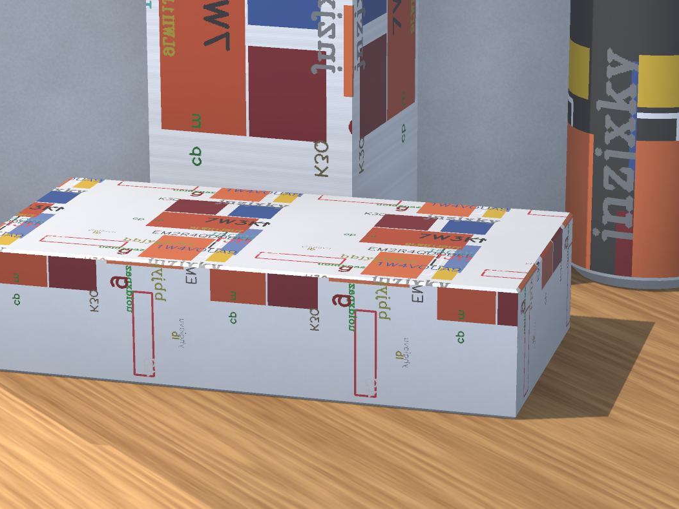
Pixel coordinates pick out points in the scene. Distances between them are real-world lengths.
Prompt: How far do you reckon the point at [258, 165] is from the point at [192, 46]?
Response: Close to 4.2 cm.

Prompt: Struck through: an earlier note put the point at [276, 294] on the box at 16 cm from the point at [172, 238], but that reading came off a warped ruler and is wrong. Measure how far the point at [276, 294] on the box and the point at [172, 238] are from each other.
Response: That's roughly 4.5 cm.

